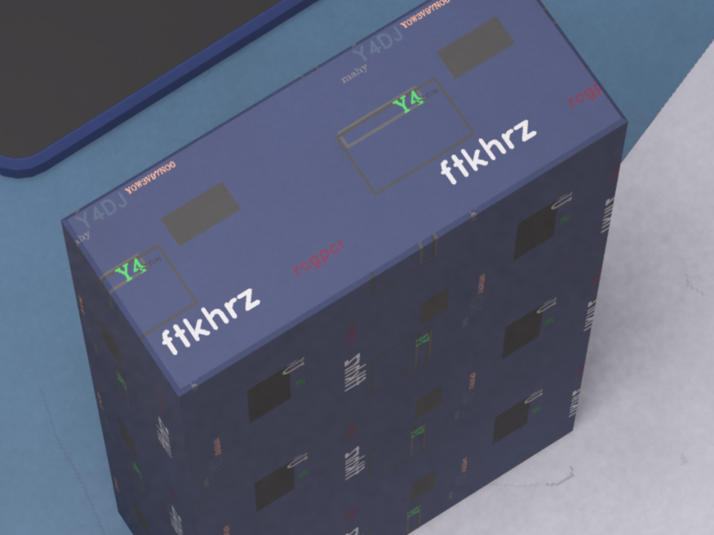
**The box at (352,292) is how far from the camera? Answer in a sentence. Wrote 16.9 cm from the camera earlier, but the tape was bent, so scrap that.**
It's roughly 64.2 cm from the lens.

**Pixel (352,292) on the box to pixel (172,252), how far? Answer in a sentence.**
That's roughly 3 cm.

